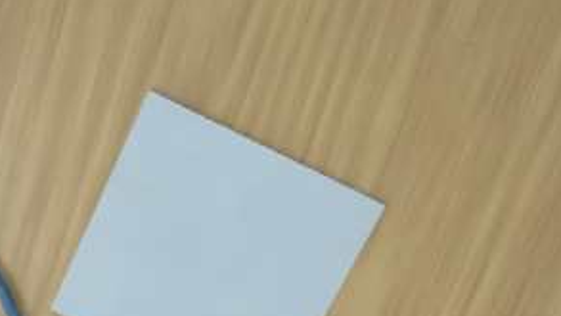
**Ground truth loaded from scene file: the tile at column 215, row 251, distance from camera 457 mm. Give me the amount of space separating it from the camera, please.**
457 mm

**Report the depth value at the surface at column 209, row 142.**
about 444 mm

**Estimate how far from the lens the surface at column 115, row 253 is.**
about 460 mm

